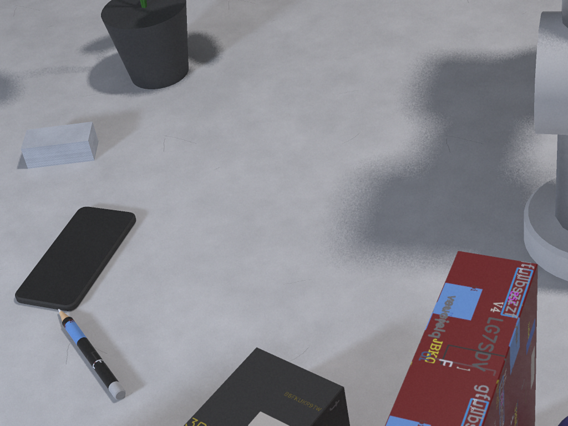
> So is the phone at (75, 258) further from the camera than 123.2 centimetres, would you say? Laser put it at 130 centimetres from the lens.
Yep
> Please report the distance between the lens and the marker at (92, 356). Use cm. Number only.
115.9
